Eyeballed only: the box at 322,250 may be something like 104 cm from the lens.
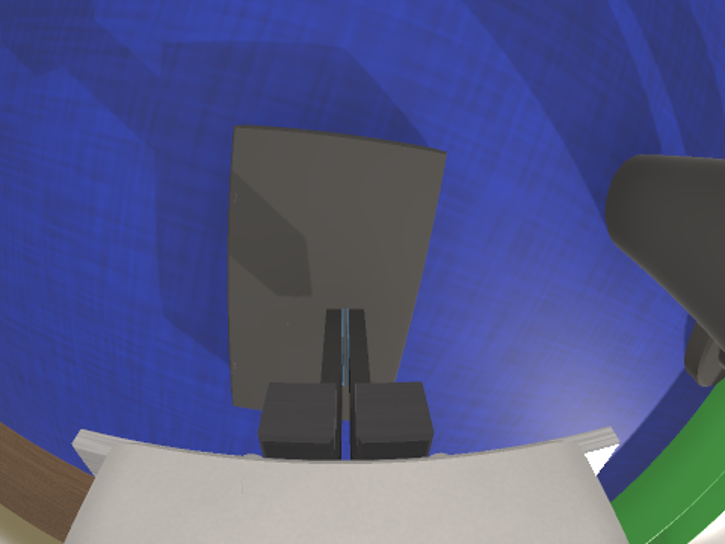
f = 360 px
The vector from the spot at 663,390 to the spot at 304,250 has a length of 29 cm.
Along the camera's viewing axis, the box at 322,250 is 12 cm out.
